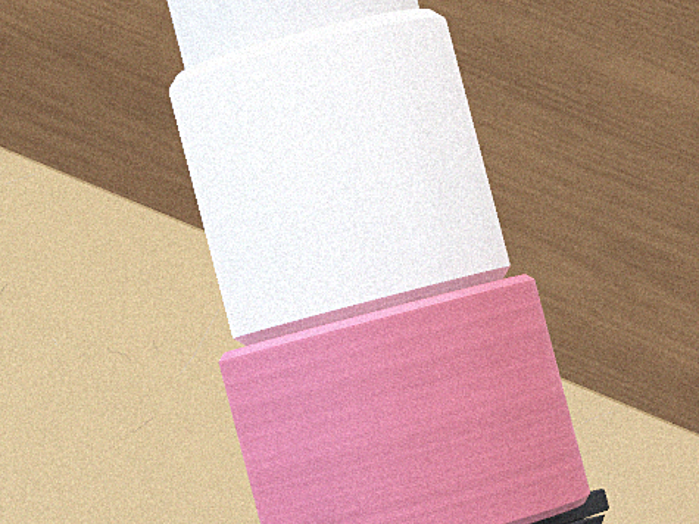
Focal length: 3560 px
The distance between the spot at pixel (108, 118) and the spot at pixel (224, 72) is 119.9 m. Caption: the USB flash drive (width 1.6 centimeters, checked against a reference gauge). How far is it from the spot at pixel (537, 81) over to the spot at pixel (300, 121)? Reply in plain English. 122.4 centimeters or so.
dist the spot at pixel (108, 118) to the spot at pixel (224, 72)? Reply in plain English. Roughly 119.9 centimeters. The 119.9 m figure must have the wrong number or unit.
